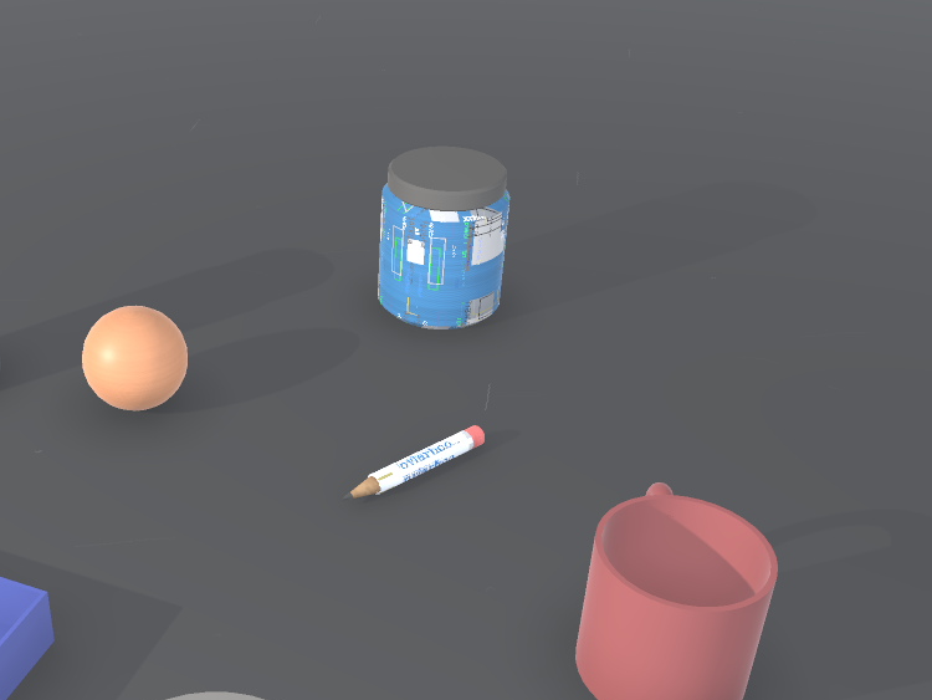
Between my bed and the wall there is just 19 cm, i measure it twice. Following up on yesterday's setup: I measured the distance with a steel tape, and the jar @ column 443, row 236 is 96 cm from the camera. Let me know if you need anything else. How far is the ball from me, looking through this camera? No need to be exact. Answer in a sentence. The ball sits 86 cm from the camera.
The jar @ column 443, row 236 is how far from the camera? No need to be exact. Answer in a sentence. Measured from the camera, the jar @ column 443, row 236 is 96 cm away.
